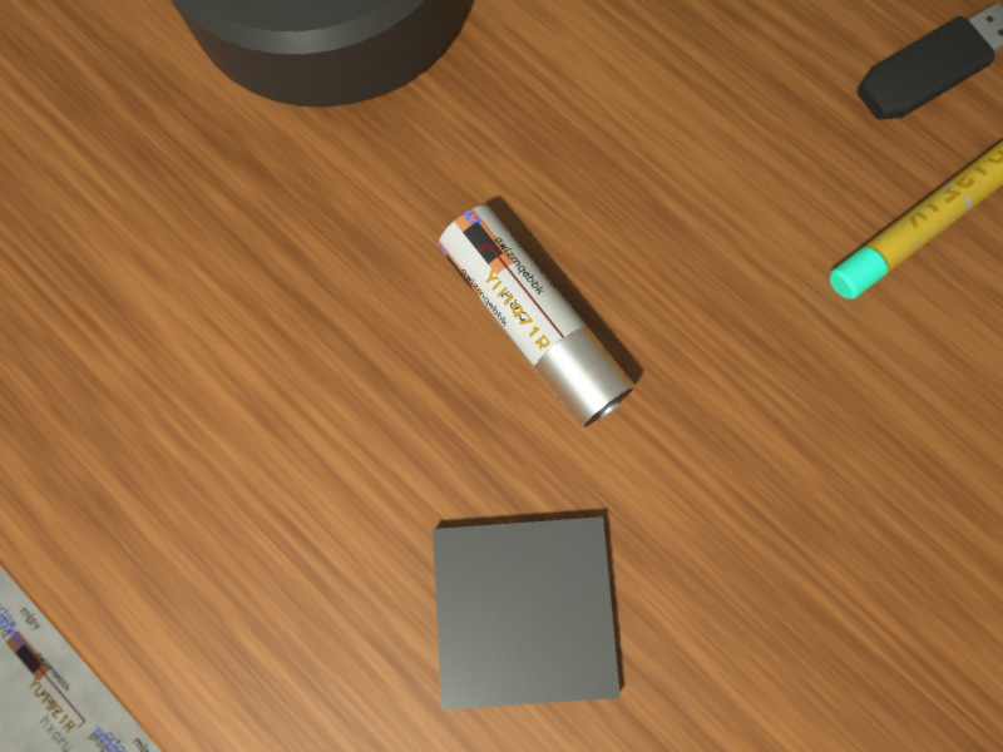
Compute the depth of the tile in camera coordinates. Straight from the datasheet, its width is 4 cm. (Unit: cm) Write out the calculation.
True size ~ 4.0 cm, as given
Opposite edges: (438, 619), (610, 607)
Size in the image = sqrt((610 - 438)**2 + (619 - 607)**2) = 172 px
Focal length ~ 850 px
Depth = focal length * true size / size in the image = 850 * 4.0 / 172 = 19.8 cm
